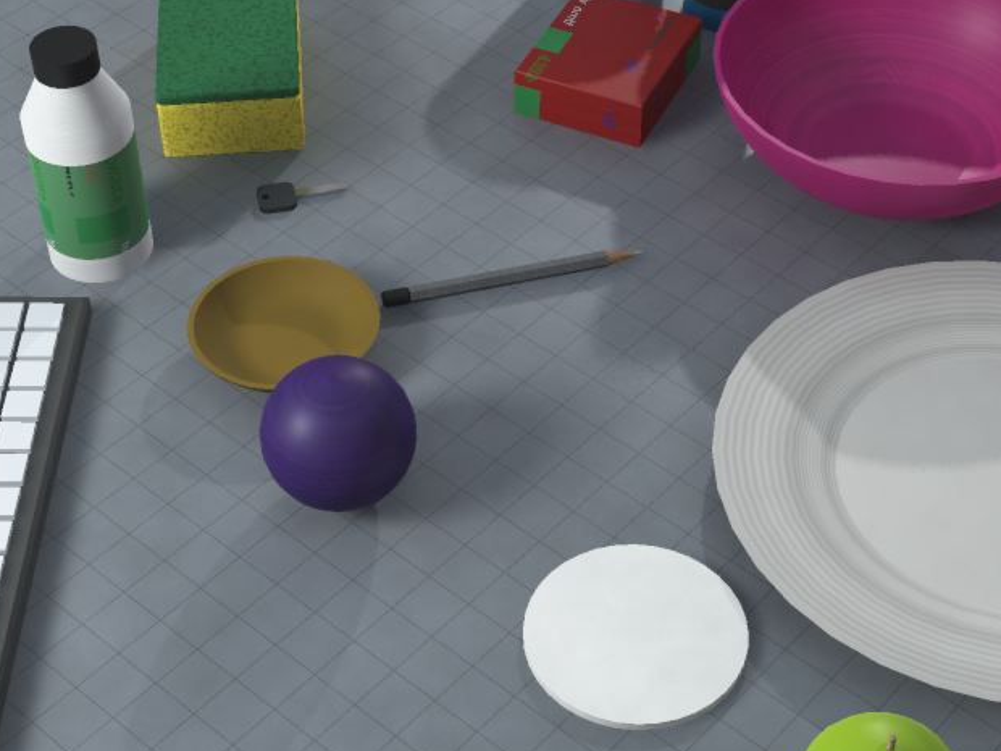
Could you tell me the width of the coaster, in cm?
Close to 9.1 centimeters.
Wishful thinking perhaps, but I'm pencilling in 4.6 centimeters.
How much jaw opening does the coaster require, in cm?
About 9.1 centimeters.
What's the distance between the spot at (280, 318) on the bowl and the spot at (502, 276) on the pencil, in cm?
About 10.8 centimeters, straight-line.
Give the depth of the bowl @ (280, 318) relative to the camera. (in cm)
It's 97 centimeters away.
